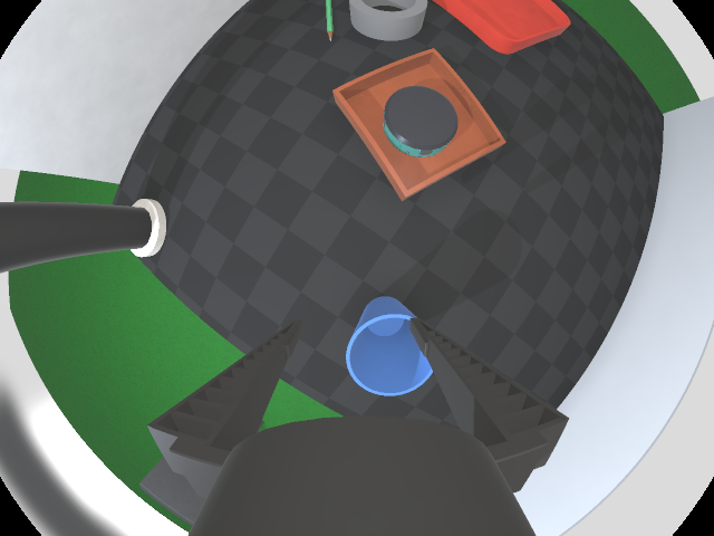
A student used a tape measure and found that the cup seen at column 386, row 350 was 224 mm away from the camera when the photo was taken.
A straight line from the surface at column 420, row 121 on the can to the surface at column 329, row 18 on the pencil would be 194 mm long.
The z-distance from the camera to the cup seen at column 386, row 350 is 224 mm.
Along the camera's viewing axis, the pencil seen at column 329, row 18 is 207 mm out.
